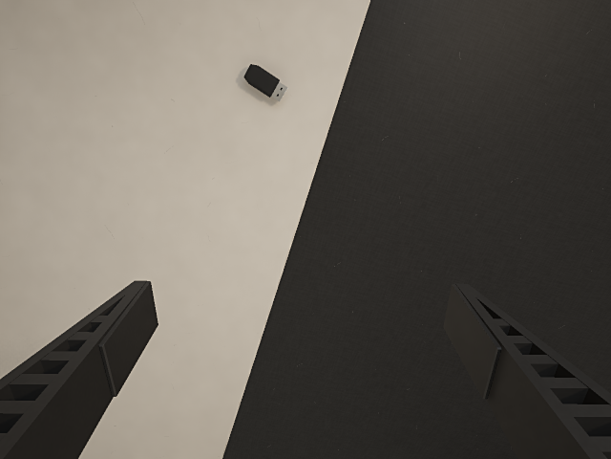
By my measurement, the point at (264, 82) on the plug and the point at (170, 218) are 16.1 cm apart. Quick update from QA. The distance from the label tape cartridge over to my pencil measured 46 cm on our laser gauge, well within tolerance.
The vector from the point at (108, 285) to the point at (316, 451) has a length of 120.1 cm.
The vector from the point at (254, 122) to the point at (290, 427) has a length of 121.6 cm.
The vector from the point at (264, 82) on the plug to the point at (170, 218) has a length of 16.1 cm.
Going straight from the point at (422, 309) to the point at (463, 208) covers 32.7 cm.
